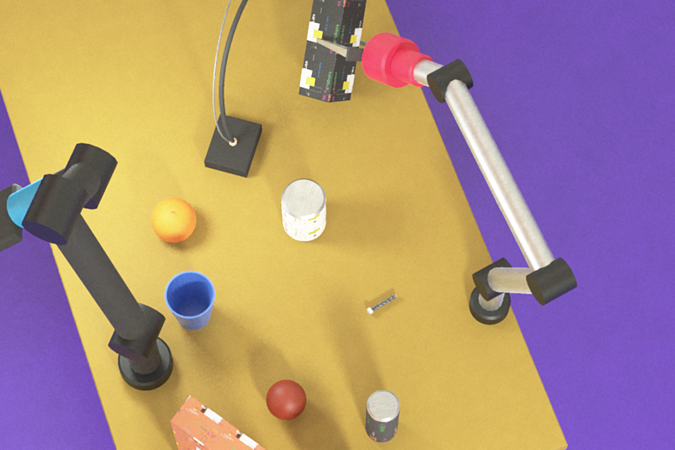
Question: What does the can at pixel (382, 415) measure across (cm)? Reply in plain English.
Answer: Edge to edge, the can at pixel (382, 415) spans 5 centimeters.

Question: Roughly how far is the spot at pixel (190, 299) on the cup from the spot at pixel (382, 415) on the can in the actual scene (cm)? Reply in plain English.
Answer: The direct distance between the spot at pixel (190, 299) on the cup and the spot at pixel (382, 415) on the can works out to 42 centimeters.

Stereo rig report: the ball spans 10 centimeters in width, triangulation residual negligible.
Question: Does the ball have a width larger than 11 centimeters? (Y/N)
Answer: N.

